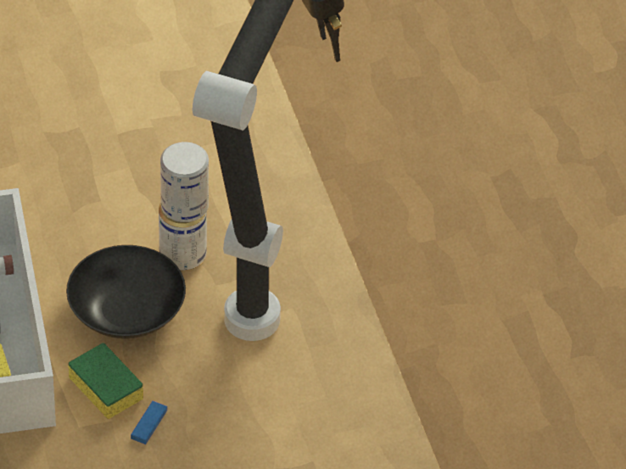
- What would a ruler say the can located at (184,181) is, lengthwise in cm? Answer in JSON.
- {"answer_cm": 12}
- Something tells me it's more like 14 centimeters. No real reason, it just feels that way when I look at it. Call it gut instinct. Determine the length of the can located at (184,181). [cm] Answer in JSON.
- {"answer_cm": 12}
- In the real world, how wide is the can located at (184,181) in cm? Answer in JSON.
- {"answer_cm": 7}
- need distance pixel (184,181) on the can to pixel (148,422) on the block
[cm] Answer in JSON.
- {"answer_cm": 37}
